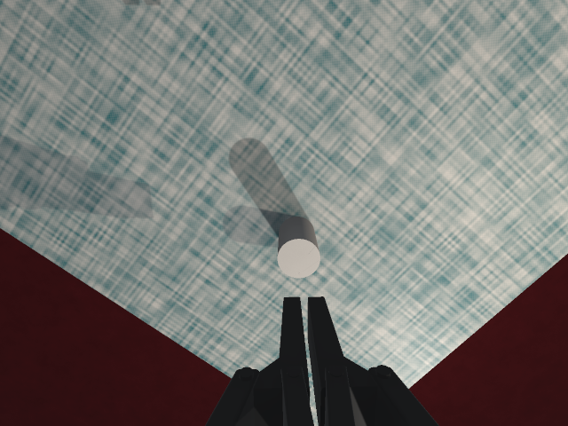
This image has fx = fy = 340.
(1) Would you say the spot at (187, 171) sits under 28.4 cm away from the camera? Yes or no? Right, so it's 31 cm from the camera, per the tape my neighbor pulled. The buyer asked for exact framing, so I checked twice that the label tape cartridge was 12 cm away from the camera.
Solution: No.
